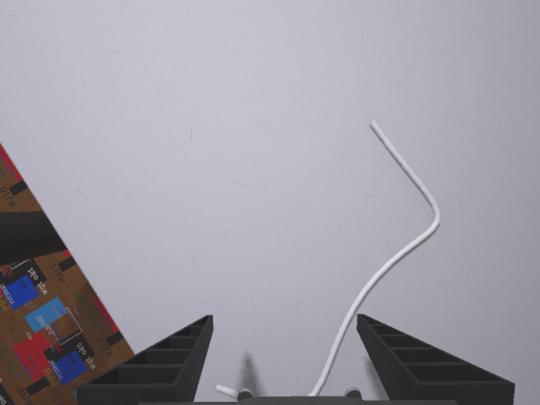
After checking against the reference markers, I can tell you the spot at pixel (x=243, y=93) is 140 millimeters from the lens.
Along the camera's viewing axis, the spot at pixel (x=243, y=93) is 140 millimeters out.
